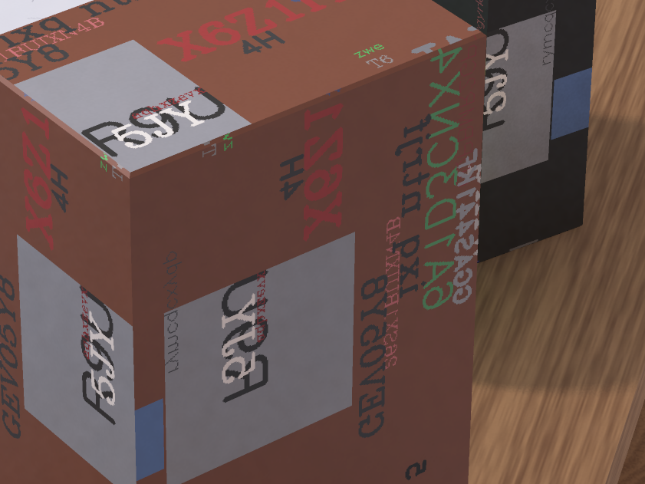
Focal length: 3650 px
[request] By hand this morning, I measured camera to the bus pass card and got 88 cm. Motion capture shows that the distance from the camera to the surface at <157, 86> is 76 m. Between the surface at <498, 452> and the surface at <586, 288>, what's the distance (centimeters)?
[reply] 7.9 cm
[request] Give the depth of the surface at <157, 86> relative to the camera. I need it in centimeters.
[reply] It looks closer to 75.6 cm, so I'd double-check that 76 m.
